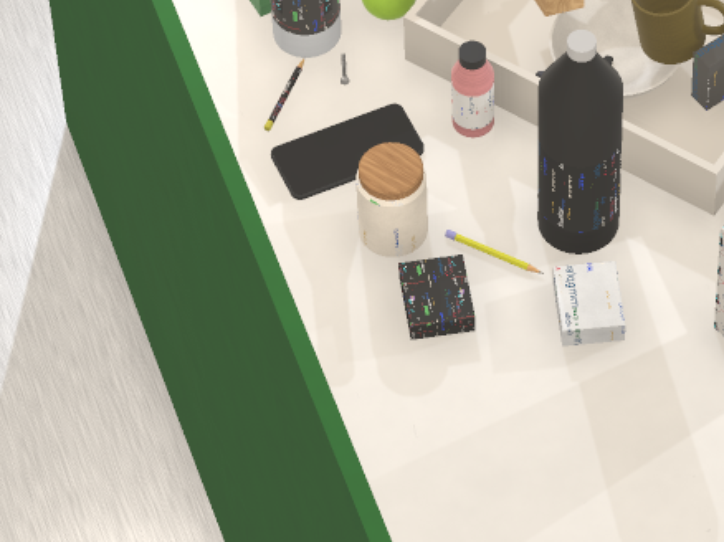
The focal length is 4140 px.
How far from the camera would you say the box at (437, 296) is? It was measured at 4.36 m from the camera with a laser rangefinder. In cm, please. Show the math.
Distance = 436.0 cm (from the question)
So the depth is 436.0 cm.
